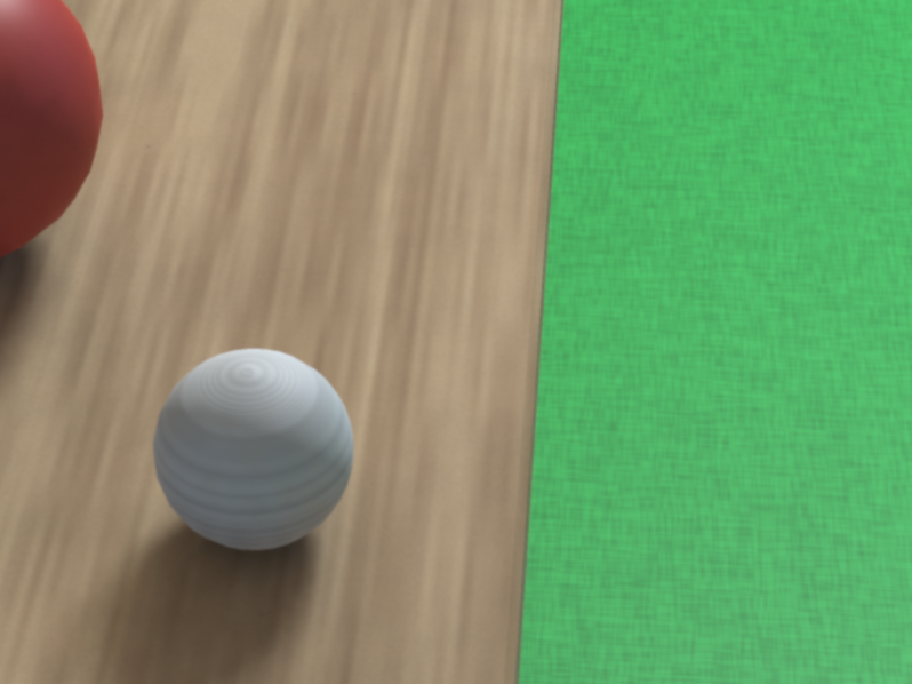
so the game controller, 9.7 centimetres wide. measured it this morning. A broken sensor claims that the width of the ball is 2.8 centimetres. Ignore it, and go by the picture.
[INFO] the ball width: 3.9 centimetres
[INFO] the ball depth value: 46.9 centimetres
